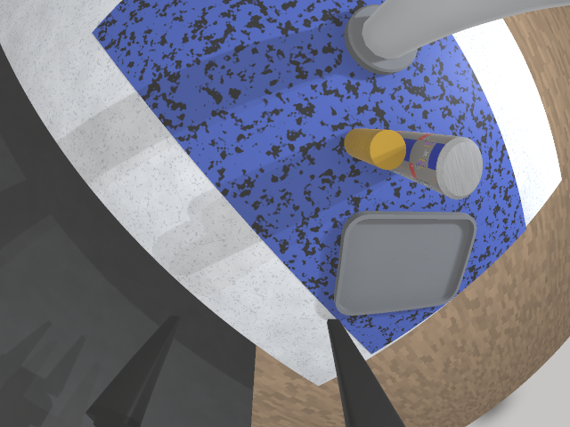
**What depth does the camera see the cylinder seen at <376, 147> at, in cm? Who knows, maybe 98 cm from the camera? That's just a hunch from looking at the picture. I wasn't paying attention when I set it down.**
21.4

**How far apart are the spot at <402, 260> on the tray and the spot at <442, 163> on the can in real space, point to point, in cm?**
21

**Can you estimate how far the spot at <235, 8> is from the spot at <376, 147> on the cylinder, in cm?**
23.3

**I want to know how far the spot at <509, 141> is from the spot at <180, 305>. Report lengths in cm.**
76.2

